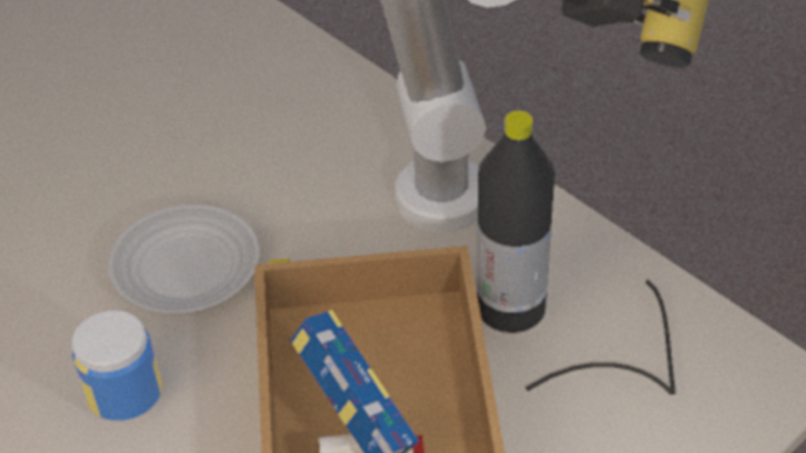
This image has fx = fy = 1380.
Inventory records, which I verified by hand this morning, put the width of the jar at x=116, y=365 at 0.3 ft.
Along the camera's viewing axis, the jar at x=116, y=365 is 5.6 ft out.
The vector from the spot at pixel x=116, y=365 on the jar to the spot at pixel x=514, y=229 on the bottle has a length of 1.7 ft.
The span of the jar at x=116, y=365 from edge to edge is 0.3 ft.
